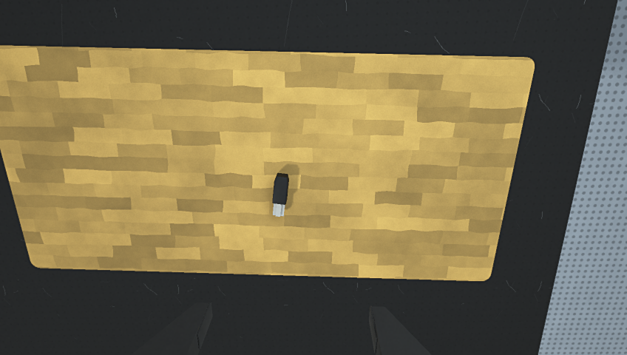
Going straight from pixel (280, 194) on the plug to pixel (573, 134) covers 297 millimeters.
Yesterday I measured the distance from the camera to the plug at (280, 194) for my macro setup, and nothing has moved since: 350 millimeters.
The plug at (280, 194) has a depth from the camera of 350 millimeters.
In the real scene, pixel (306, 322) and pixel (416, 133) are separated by 237 millimeters, point to point.
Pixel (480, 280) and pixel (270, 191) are 237 millimeters apart.
